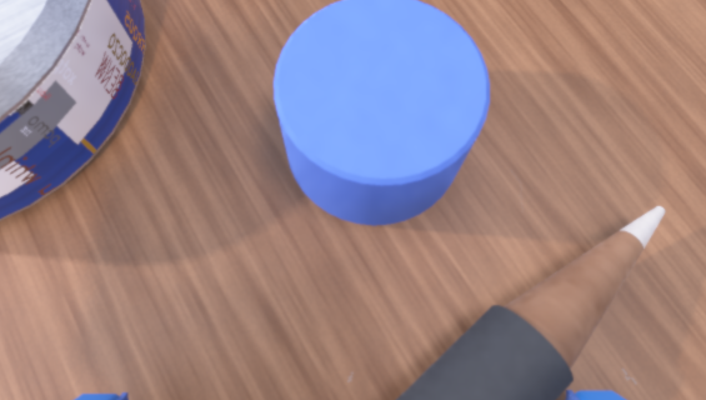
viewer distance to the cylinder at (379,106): 9.6 cm
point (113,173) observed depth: 11.9 cm
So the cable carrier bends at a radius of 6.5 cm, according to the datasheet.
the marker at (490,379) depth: 9.1 cm
